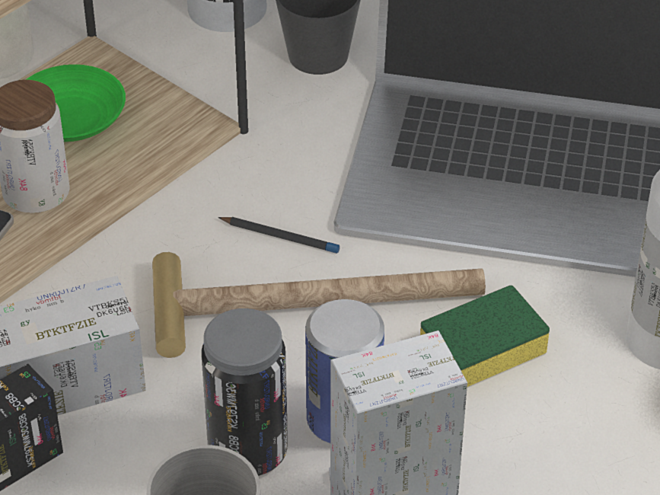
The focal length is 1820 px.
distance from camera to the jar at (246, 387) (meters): 1.47
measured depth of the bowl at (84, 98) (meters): 1.89
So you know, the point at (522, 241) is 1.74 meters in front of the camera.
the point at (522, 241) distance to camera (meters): 1.74
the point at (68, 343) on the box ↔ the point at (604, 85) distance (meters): 0.64
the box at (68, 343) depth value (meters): 1.55
